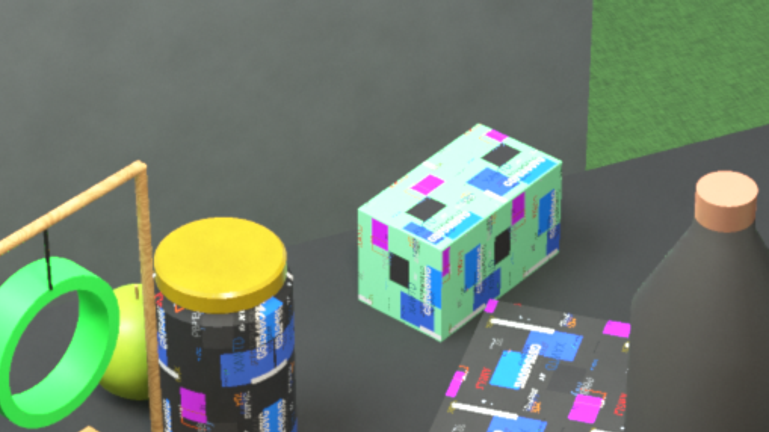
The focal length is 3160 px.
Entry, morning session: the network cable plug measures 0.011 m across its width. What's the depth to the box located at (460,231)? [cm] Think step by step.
Real size: about 9.7 cm
Endpoints: (415, 170), (505, 291)
Size in the image = sqrt((505 - 415)^2 + (291 - 170)^2) = 151 px
Depth = focal length * real size / size in the image = 3160 * 9.7 / 151 = 203.0 cm
